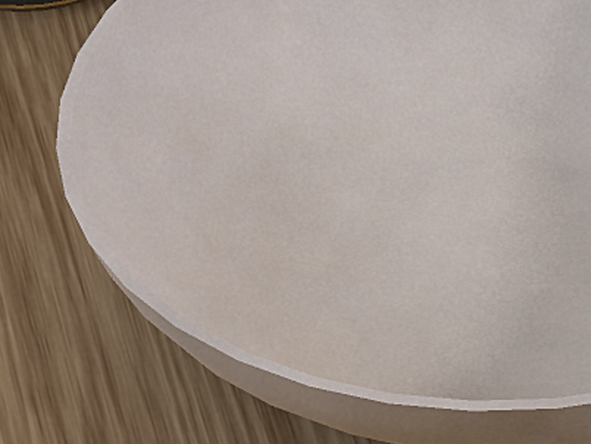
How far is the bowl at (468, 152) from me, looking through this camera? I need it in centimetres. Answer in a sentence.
In camera coordinates, the bowl at (468, 152) has a depth of 87.4 centimetres.

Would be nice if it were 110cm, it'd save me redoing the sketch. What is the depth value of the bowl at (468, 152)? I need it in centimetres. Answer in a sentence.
The z-distance from the camera to the bowl at (468, 152) is 87.4 centimetres.

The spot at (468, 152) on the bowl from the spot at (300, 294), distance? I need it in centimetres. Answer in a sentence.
The direct distance between the spot at (468, 152) on the bowl and the spot at (300, 294) works out to 6.4 centimetres.

